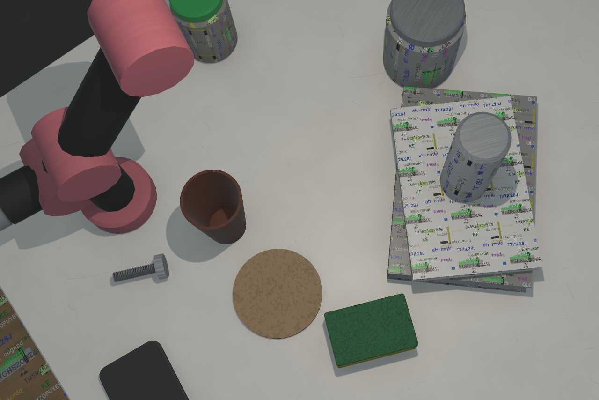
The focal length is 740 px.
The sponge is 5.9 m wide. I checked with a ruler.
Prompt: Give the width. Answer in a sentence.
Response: That 5.9 m doesn't fit this picture. I'd estimate 0.06 m.

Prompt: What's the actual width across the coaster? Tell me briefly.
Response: About 0.103 m.

